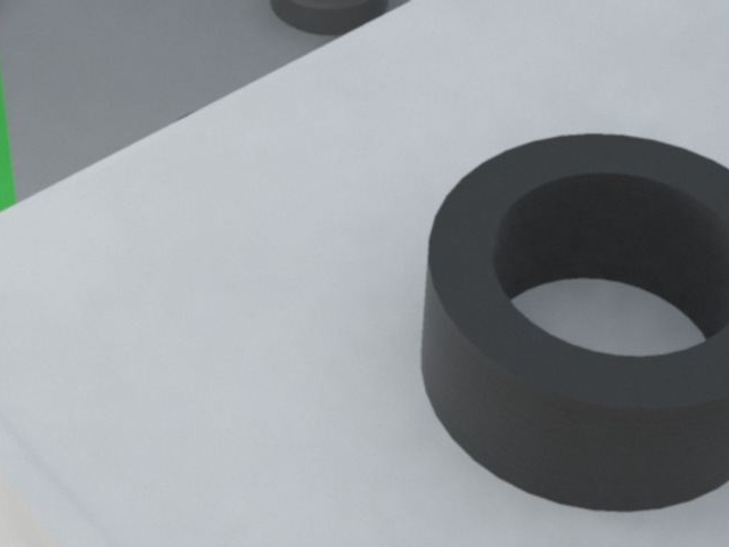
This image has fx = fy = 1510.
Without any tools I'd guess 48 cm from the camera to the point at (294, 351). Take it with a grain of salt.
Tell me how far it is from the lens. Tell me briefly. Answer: I'd say 48.2 cm.
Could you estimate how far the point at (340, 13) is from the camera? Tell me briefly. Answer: I'd say 130.3 cm.
